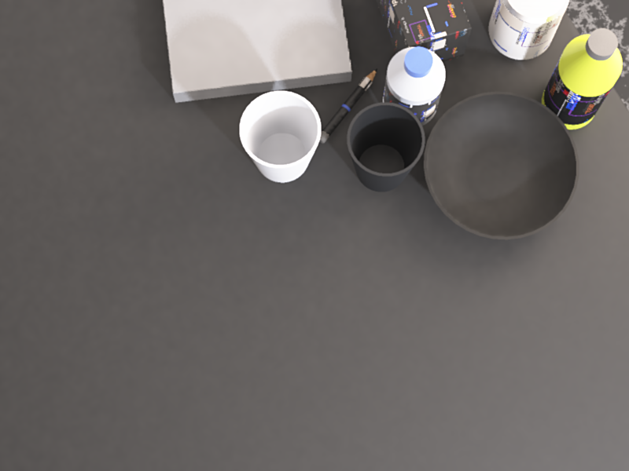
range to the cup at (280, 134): 145 cm.
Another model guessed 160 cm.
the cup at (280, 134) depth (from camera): 145 cm.
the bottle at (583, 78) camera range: 133 cm.
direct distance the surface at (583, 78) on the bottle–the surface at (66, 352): 62 cm.
